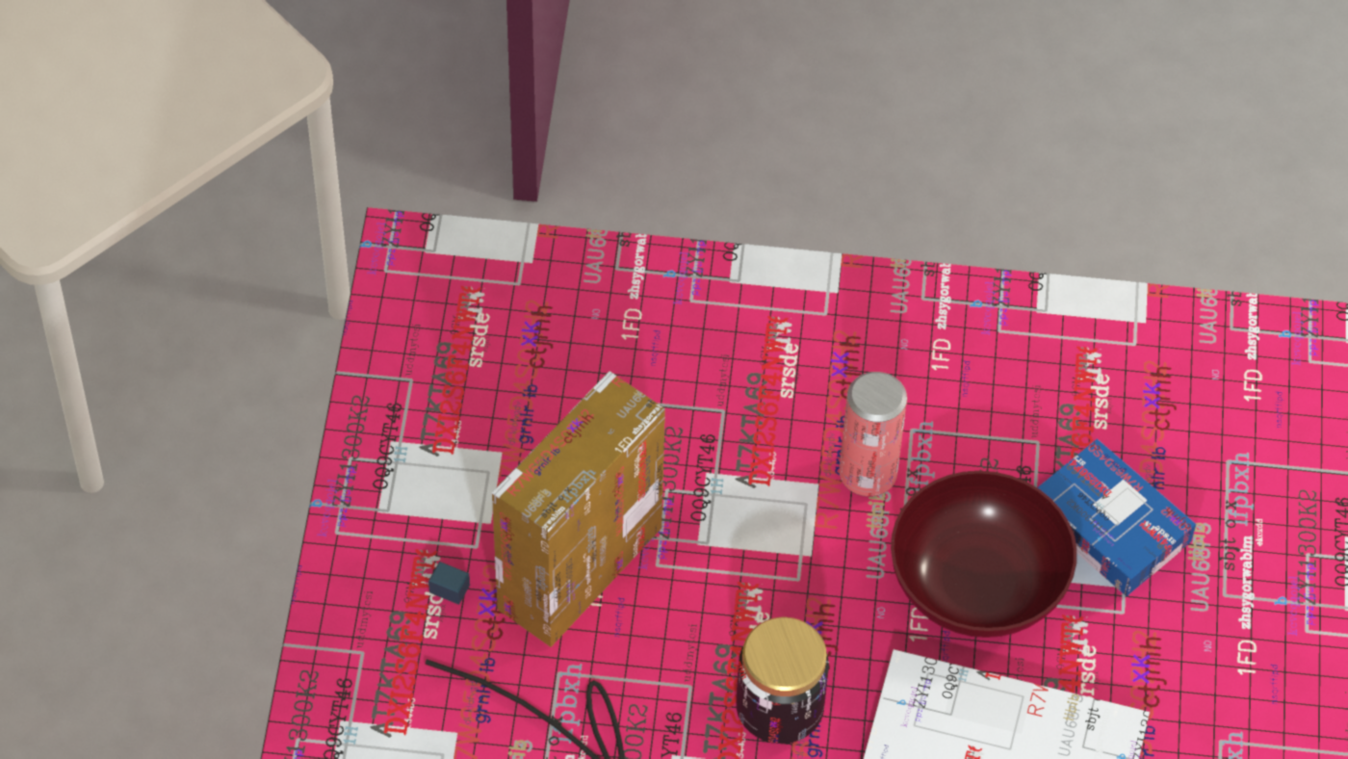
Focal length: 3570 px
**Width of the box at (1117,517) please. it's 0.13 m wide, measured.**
0.13 m

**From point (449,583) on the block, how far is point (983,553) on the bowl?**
approximately 0.49 m

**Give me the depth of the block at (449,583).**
approximately 3.2 m

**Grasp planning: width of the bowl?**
approximately 0.16 m

